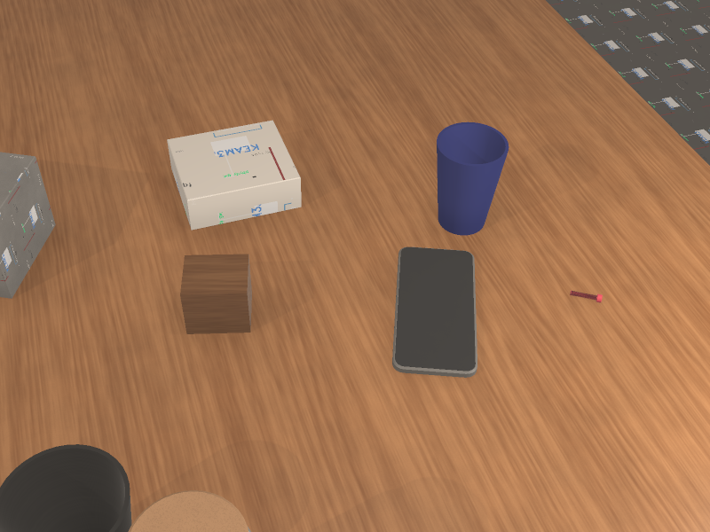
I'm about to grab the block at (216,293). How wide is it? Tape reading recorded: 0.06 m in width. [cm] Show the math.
Real span = 6.0 cm (given)
So the width is 6.0 cm.
